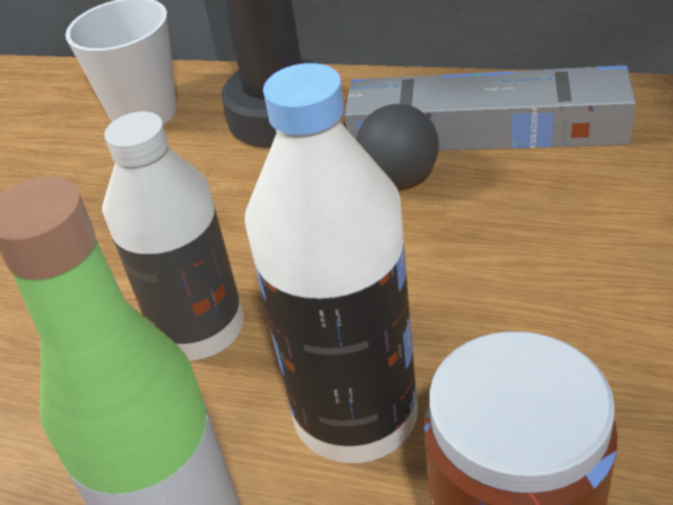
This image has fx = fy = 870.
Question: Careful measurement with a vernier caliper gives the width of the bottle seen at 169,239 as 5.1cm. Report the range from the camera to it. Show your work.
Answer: Real span = 5.1 cm, as given
Edge pixels: (118, 252), (217, 219)
Span in the image = √((217 - 118)² + (252 - 219)²) = 104 px
Depth = focal length · real span / span in the image = 870 · 5.1 / 104 = 42.7 cm
